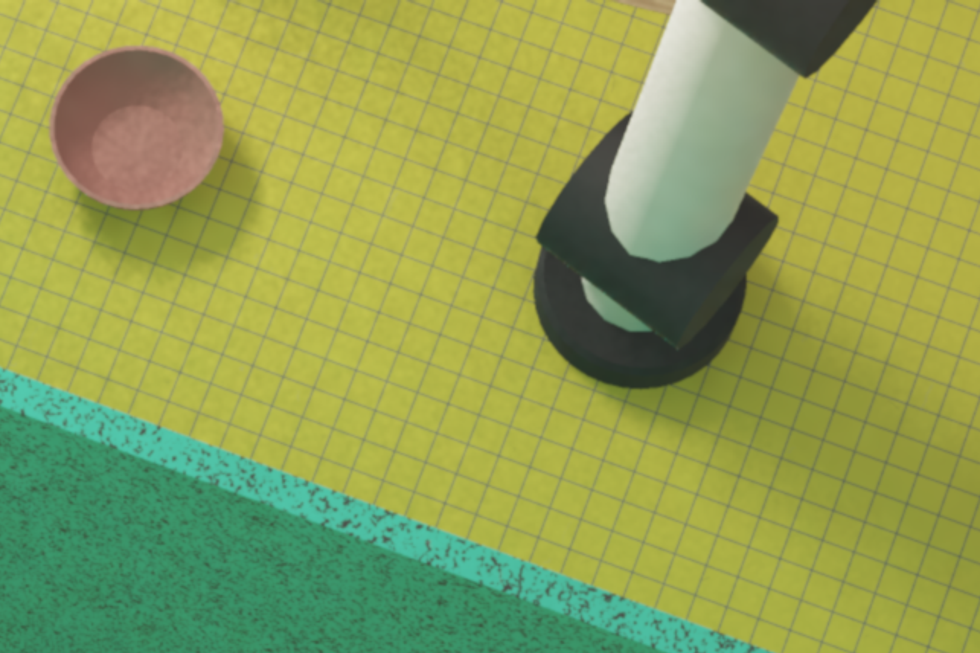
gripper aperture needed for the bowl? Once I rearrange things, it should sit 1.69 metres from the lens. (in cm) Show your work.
Depth ≈ 251.6 cm
Edge pixels: (76, 186), (196, 67)
Size in the image = √((196 - 76)² + (186 - 67)²) = 169 px
Focal length ≈ 3960 px
Real size = depth · size in the image / focal length = 251.6 · 169 / 3960 = 10.7 cm
